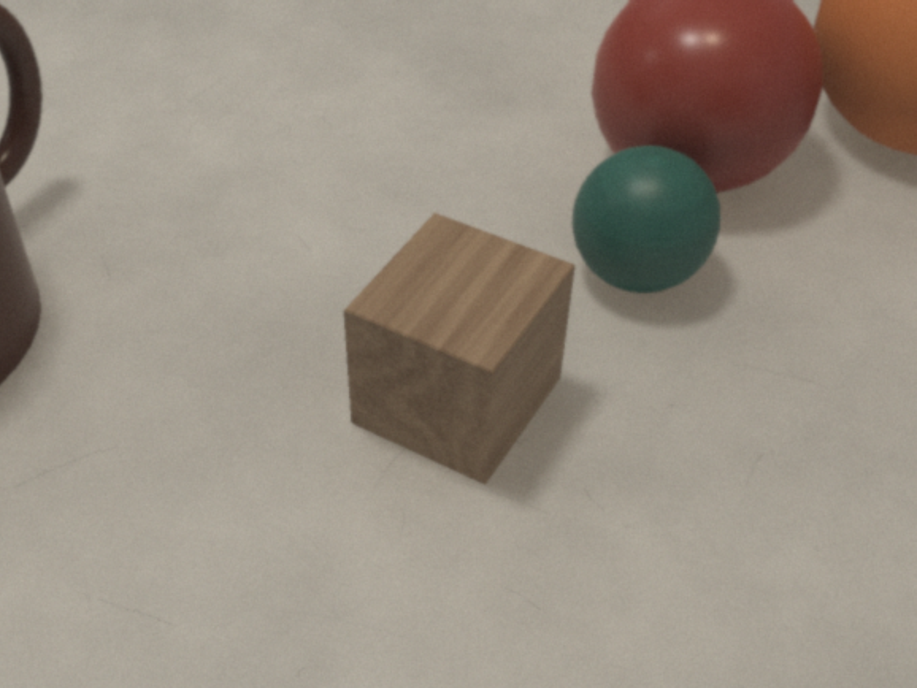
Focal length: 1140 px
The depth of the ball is 315 millimeters.
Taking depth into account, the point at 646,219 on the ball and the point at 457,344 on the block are 78 millimeters apart.
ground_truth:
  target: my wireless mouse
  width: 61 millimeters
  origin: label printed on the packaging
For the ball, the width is 41 millimeters.
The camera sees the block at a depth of 270 millimeters.
